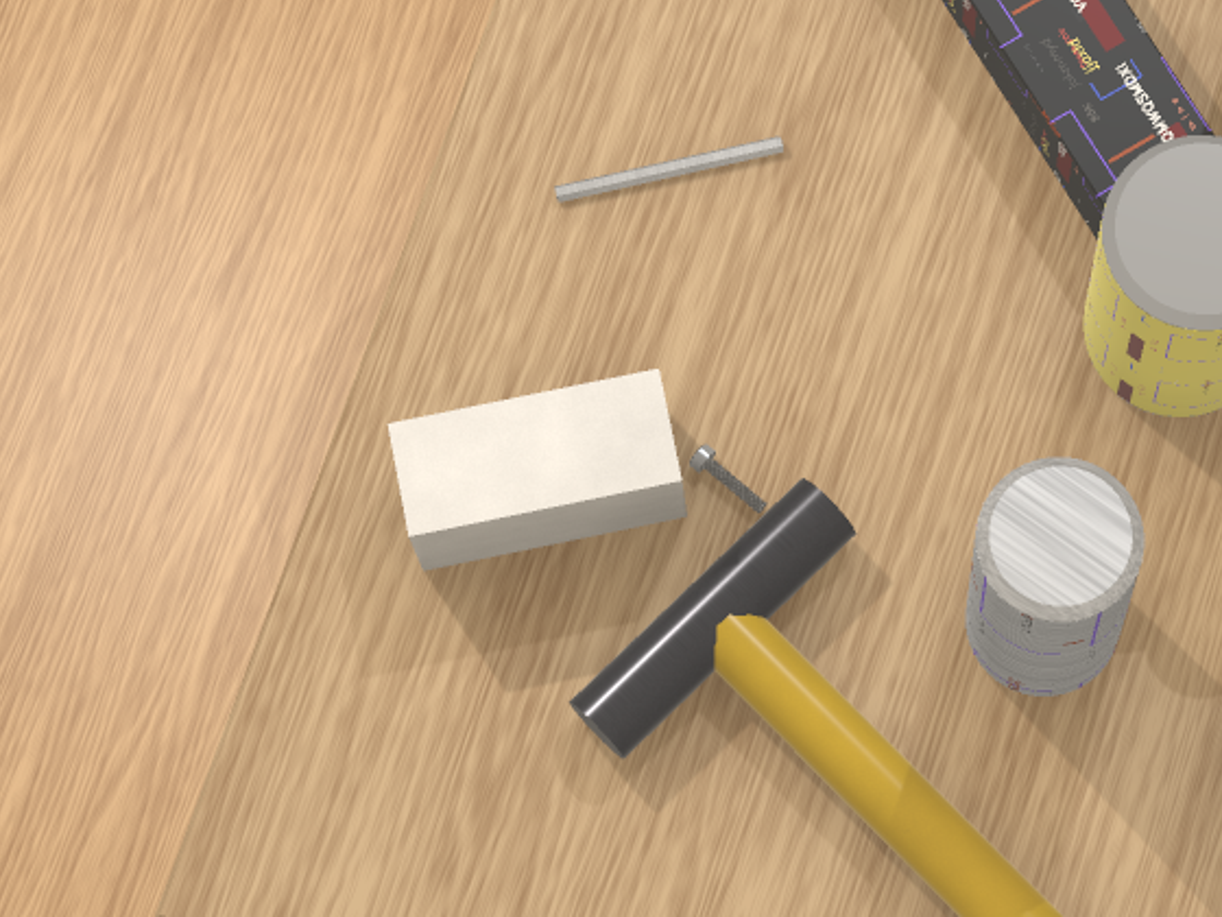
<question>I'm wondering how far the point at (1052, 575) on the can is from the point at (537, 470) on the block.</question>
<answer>0.19 m.</answer>
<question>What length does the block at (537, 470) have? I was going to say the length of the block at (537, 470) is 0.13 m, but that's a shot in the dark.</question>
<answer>0.09 m.</answer>
